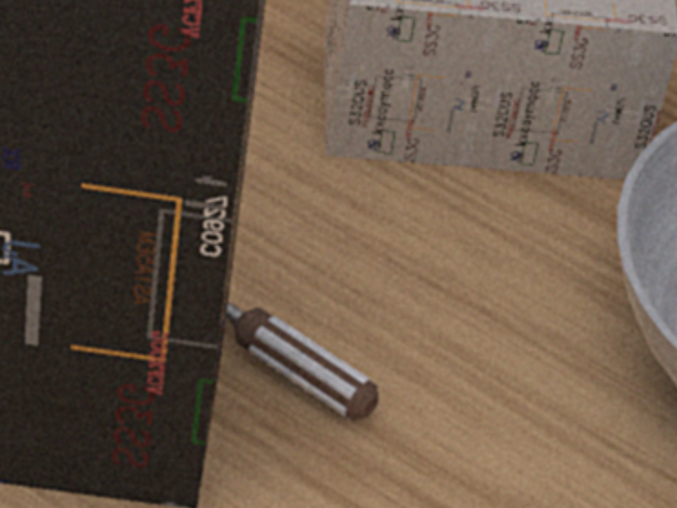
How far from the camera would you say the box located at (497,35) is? about 932 millimetres
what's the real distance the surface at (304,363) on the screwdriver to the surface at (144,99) about 173 millimetres
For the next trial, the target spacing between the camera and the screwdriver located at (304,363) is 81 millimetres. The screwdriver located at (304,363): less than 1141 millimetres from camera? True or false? true
